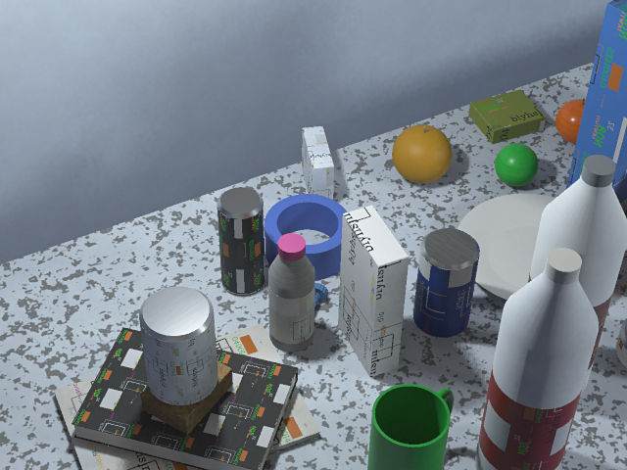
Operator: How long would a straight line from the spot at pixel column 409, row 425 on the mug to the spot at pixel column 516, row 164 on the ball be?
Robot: 447 mm
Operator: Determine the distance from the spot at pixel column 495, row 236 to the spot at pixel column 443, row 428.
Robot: 377 mm
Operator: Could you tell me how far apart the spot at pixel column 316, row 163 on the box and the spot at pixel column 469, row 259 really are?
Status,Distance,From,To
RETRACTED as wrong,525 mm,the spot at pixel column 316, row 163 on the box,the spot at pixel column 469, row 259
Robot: 279 mm
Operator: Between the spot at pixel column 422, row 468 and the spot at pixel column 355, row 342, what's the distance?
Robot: 224 mm
